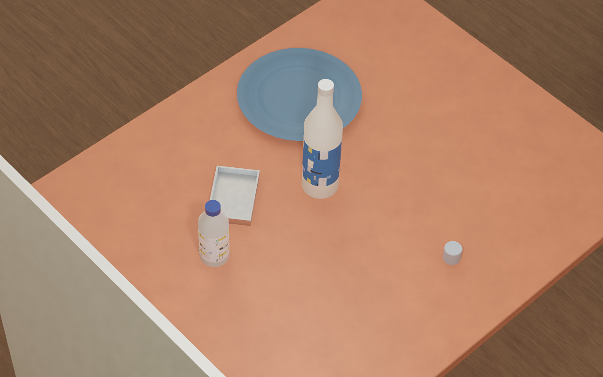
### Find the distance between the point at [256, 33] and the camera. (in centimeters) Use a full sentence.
The camera is separated from the point at [256, 33] by 440 centimeters.

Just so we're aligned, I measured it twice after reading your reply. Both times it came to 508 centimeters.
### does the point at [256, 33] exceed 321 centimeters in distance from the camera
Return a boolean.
True

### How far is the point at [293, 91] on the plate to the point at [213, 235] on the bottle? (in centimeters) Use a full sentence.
The direct distance between the point at [293, 91] on the plate and the point at [213, 235] on the bottle works out to 57 centimeters.

